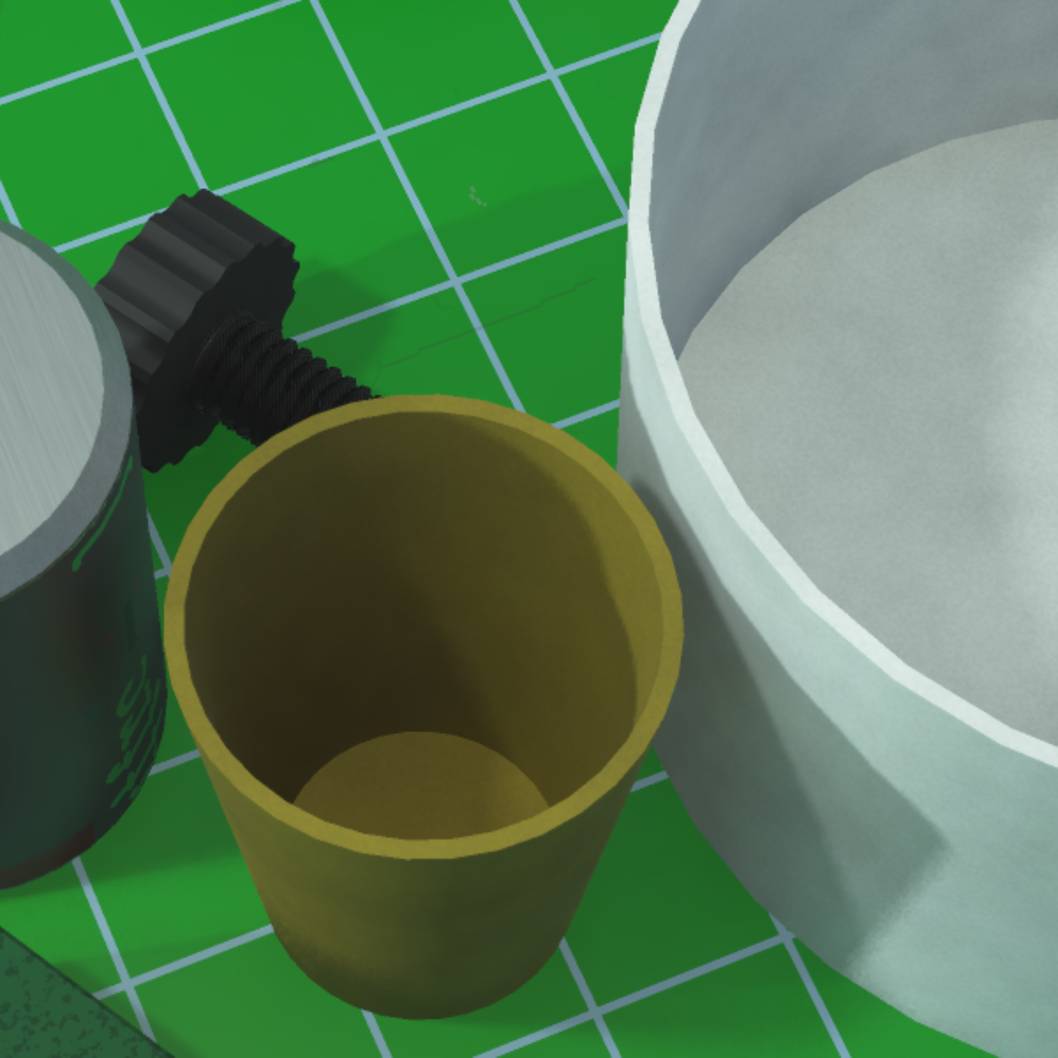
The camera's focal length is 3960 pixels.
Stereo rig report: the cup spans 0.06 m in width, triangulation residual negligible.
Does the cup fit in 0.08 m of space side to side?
yes

